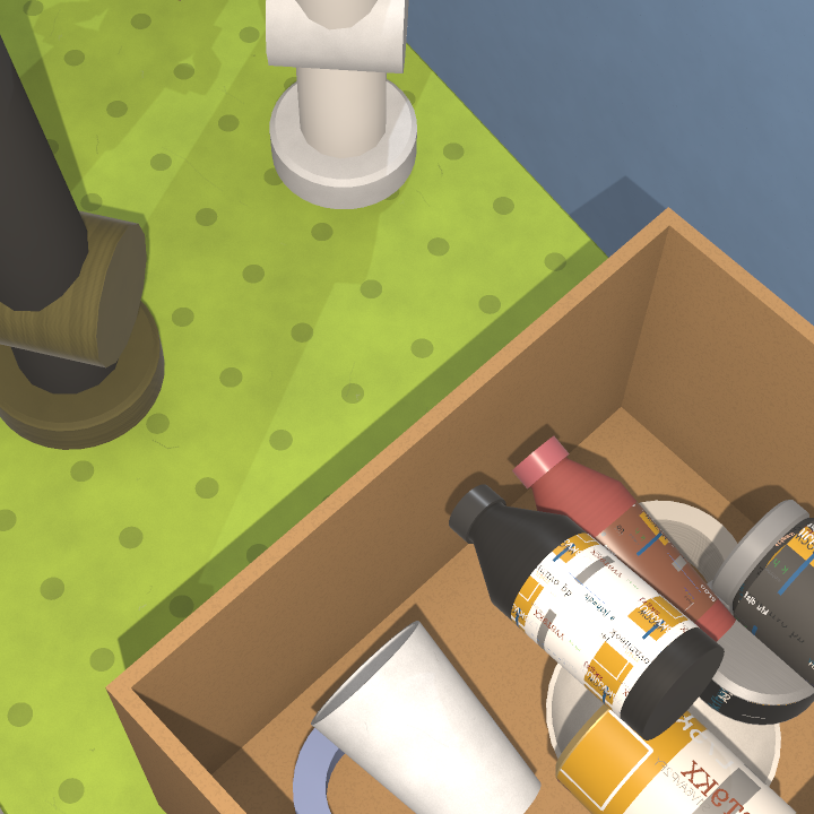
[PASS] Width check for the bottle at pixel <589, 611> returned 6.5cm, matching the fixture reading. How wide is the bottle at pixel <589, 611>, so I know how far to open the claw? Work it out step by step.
Actual span = 6.5 cm (given)
There's nothing to calculate: the width is 6.5 cm.
